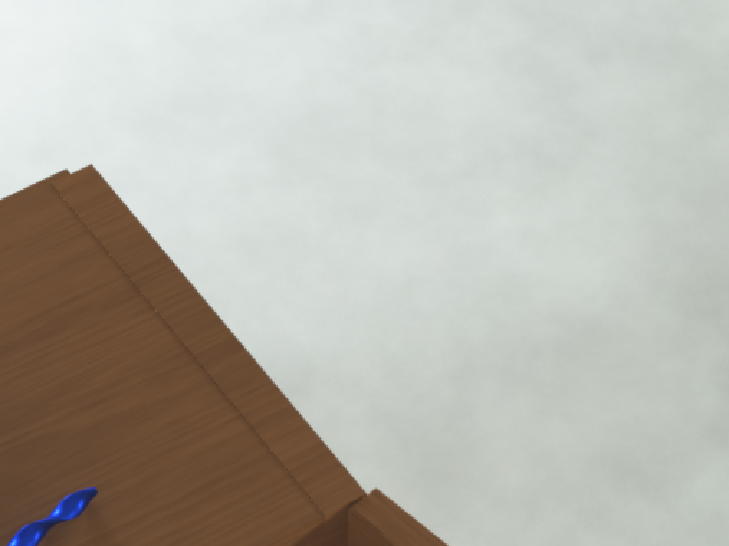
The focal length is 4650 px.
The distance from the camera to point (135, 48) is 2.41 m.
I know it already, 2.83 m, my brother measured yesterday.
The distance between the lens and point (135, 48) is 2.83 m.
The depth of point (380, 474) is 2.62 m.
